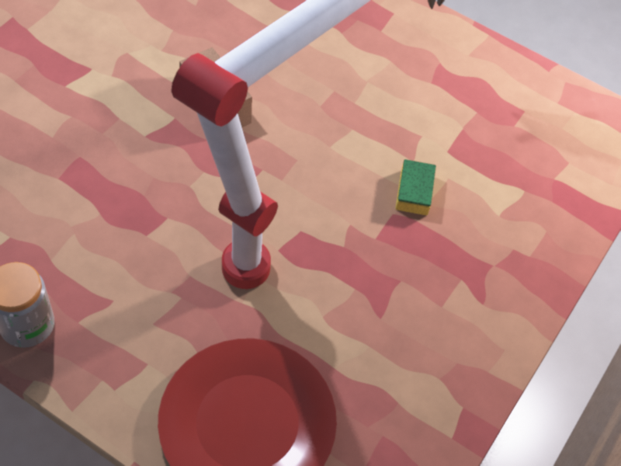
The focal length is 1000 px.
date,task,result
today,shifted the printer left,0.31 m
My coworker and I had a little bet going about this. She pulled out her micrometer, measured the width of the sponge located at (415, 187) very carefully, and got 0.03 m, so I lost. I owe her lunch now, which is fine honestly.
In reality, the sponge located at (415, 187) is 0.03 m wide.
